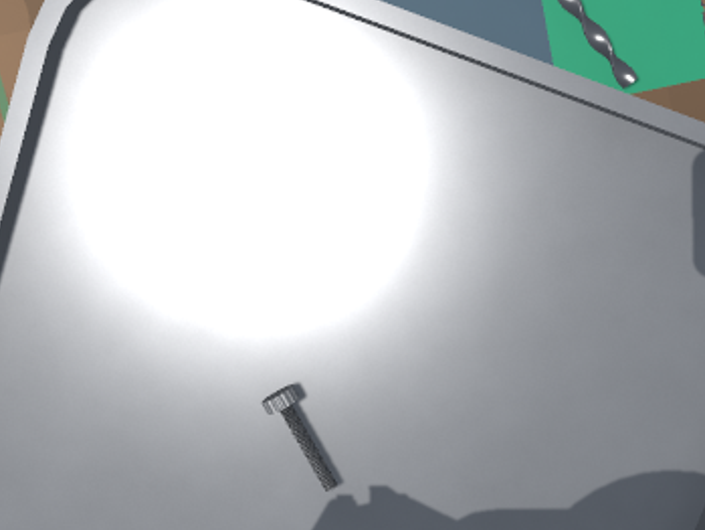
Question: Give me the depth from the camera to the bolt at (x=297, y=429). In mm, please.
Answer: 266 millimetres.

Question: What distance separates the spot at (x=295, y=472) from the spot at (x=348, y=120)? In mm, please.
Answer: 120 millimetres.

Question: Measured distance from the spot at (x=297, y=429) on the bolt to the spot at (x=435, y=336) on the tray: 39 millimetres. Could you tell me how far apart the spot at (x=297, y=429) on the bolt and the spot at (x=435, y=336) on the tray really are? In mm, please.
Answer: 39 millimetres.

